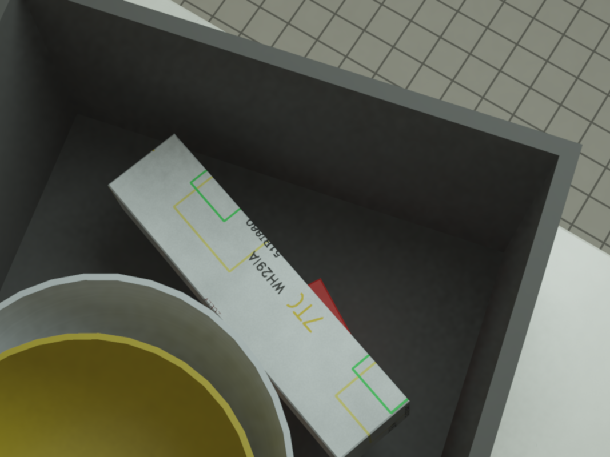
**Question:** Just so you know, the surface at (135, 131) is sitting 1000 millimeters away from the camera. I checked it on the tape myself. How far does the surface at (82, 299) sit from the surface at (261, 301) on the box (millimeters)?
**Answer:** About 133 millimeters.

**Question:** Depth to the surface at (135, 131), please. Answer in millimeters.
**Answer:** 1000 millimeters.

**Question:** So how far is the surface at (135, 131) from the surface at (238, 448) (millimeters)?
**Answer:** About 360 millimeters.

